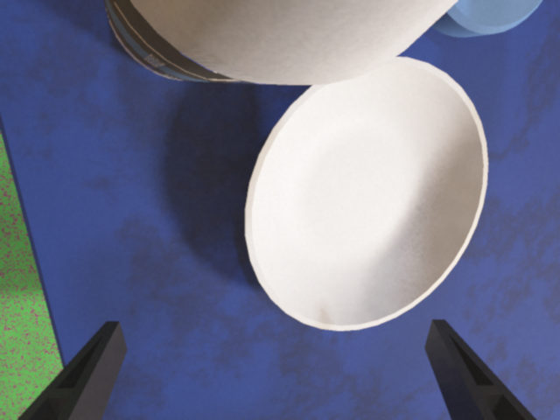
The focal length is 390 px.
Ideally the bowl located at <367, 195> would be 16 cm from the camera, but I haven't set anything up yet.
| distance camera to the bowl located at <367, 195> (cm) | 21.1 |
